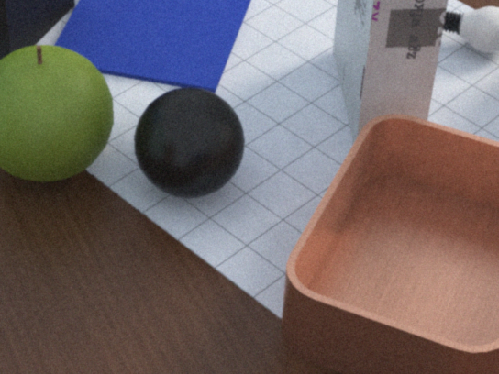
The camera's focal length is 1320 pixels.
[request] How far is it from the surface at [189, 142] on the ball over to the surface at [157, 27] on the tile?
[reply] 161 mm
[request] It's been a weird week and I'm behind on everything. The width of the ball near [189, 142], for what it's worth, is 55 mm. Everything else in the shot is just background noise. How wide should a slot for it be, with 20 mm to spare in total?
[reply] 75 mm
